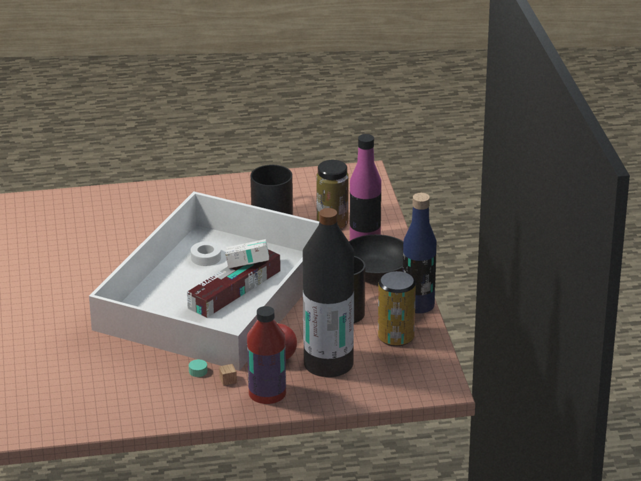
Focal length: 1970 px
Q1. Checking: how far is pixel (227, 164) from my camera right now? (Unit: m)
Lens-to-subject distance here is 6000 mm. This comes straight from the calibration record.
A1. 6 metres

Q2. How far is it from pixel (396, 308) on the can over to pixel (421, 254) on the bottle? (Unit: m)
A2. 0.13 metres

